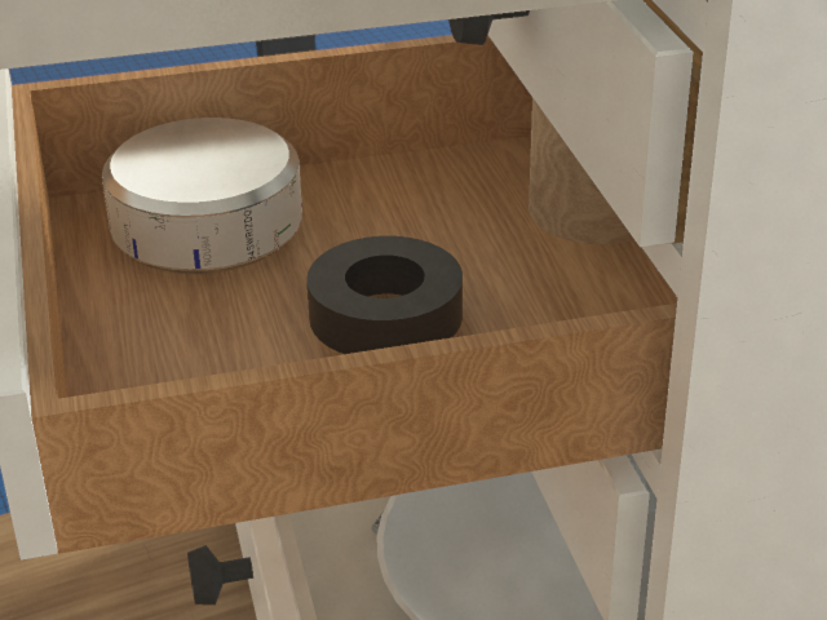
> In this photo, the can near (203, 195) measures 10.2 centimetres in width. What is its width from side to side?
10.2 centimetres
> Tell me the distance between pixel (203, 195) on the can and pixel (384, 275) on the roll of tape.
10.2 centimetres
